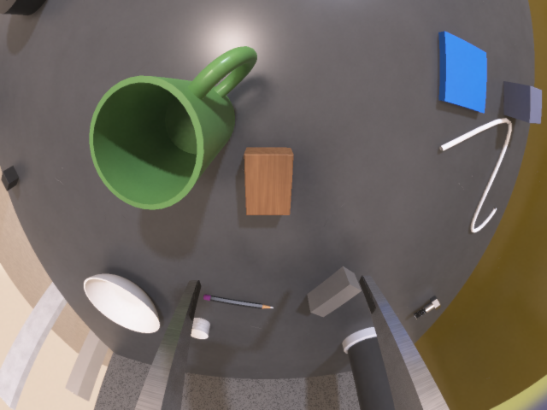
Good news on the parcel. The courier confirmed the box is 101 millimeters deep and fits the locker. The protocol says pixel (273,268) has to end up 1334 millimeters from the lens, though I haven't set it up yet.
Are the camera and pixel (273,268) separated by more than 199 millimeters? Yep
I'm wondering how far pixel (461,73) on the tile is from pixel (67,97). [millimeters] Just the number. 418
